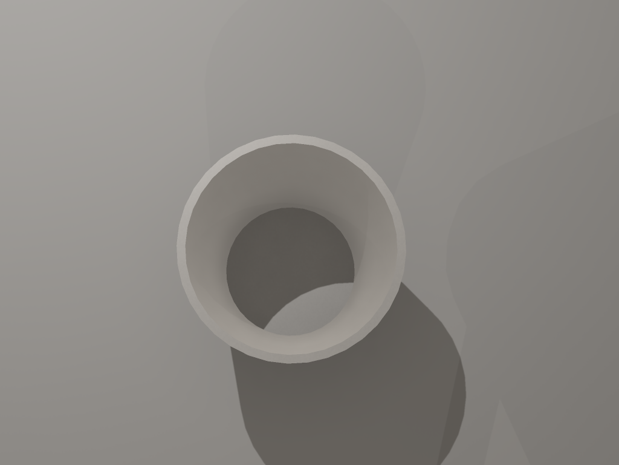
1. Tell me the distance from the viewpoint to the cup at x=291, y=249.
about 0.931 m
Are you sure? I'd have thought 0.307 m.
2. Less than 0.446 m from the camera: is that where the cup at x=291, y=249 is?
nope
